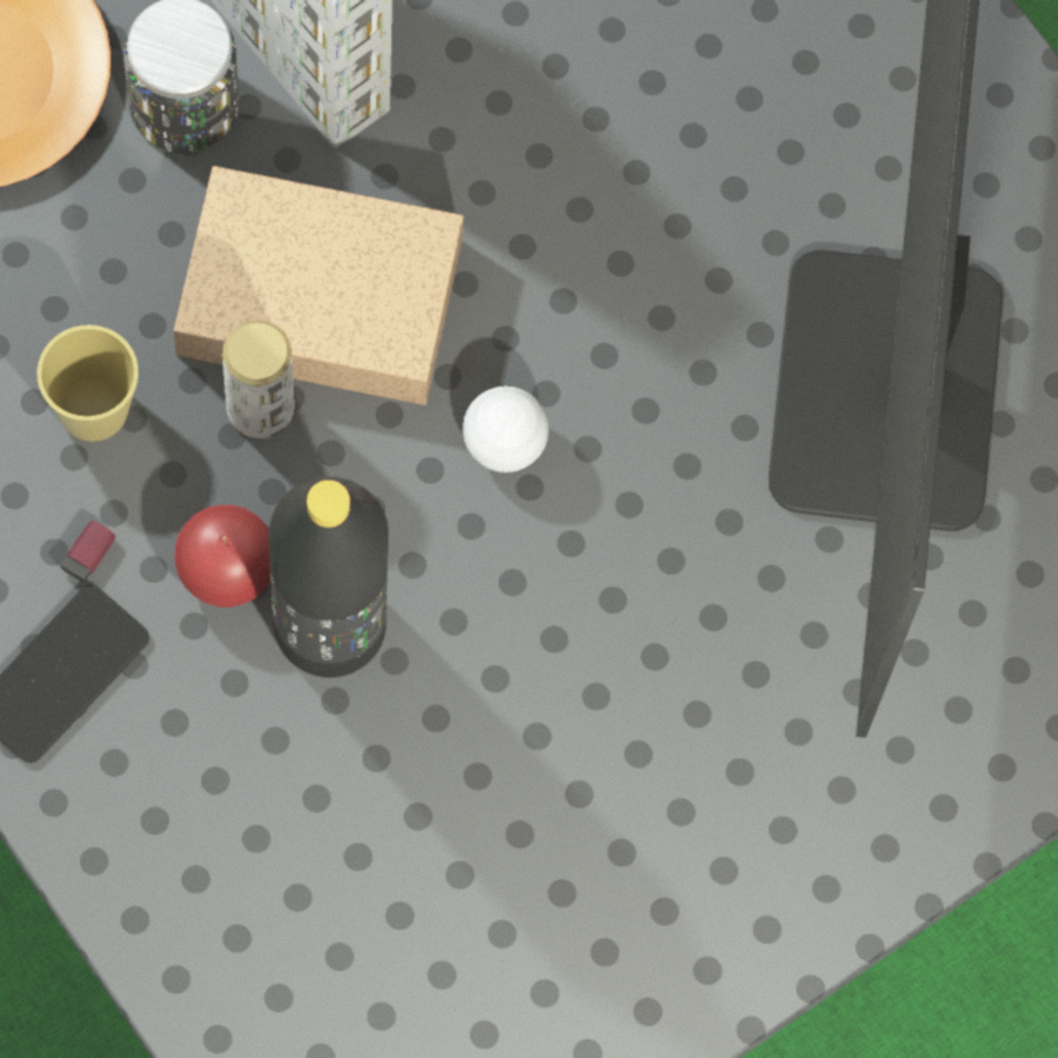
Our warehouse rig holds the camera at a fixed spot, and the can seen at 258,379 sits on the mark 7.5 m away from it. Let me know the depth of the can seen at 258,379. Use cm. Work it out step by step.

Depth = 750.0 cm (as stated)
So the depth is 750.0 cm.
